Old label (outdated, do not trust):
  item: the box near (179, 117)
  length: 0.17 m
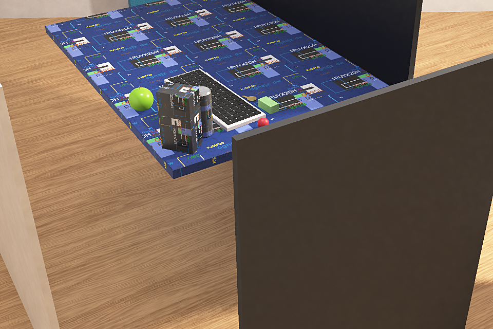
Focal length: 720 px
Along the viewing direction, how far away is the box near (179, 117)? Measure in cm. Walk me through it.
Actual size ≈ 18.1 cm
Endpoints: (177, 83), (181, 152)
Size in pixels = √((181 - 177)² + (152 - 83)²) = 69 px
Distance from the camera = focal length × actual size / size in pixels = 720 × 18.1 / 69 = 188.9 cm
